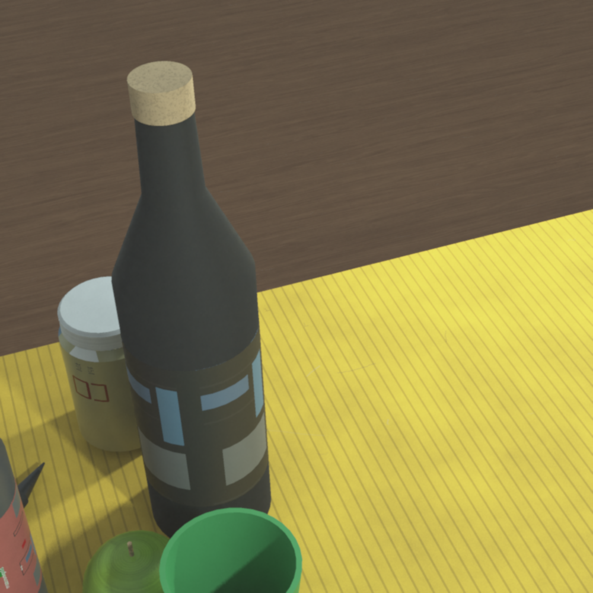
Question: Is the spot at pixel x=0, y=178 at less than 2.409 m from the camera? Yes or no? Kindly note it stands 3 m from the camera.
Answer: No

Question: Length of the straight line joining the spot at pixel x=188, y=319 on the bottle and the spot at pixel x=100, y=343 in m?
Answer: Approximately 0.185 m

